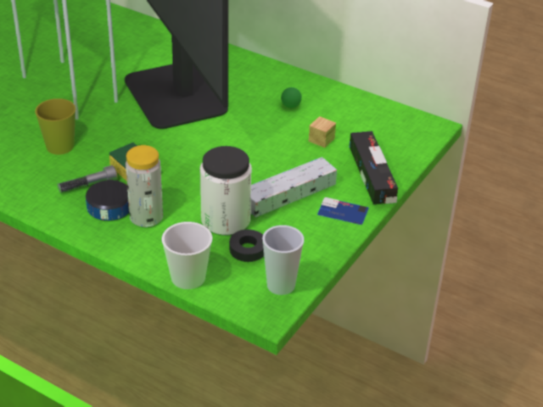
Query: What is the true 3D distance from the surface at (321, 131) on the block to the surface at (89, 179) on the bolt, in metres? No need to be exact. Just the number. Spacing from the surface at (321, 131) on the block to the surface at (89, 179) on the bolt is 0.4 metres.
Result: 0.4
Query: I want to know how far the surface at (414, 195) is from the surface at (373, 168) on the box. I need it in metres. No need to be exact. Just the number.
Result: 0.3
